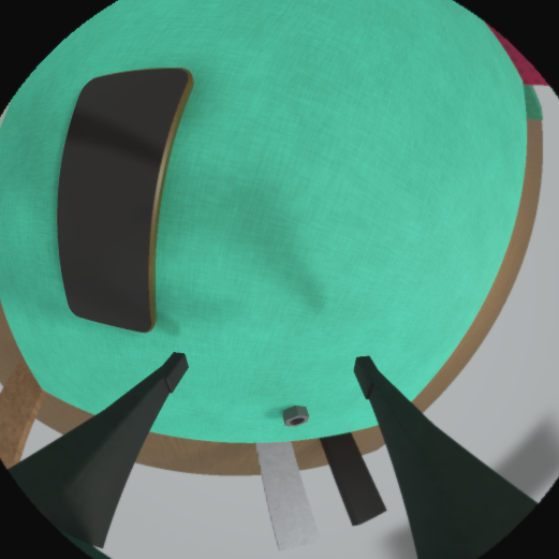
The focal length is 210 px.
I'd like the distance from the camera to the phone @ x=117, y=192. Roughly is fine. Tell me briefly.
The depth is 0.08 m.
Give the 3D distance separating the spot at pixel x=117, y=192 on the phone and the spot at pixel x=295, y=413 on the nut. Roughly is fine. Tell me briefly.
~0.24 m
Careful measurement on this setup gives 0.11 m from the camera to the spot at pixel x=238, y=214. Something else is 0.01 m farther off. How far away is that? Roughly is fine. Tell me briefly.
It works out to 0.12 m.
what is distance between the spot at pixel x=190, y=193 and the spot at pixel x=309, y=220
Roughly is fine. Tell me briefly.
Straight line: 0.07 m.
